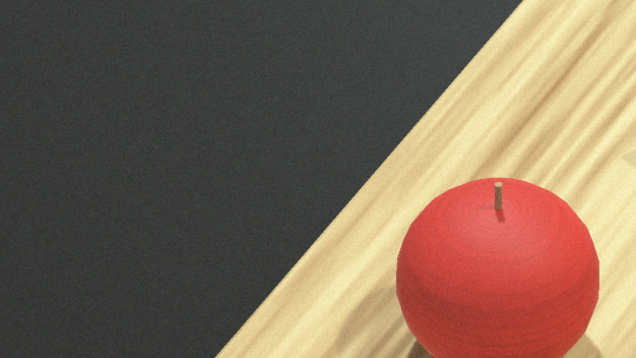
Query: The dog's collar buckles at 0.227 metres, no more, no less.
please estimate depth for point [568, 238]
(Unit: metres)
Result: 1.193 metres
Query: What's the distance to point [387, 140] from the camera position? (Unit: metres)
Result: 1.744 metres
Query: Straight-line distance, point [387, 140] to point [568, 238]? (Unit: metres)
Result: 0.555 metres
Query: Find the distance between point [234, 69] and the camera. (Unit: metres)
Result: 1.571 metres
